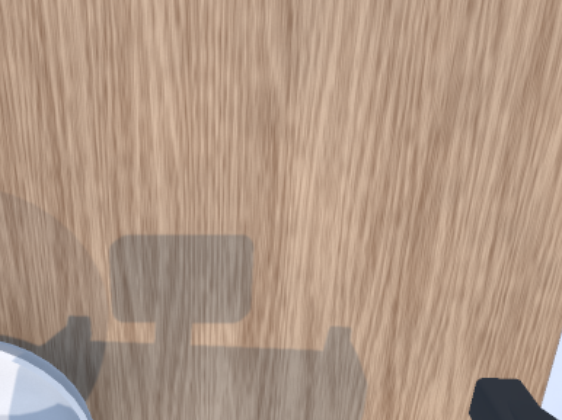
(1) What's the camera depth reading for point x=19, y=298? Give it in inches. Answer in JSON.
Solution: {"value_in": 8.9}
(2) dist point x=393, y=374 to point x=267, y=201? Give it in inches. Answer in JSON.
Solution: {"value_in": 3.9}
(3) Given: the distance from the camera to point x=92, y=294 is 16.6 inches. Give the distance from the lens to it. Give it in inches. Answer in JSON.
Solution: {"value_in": 16.6}
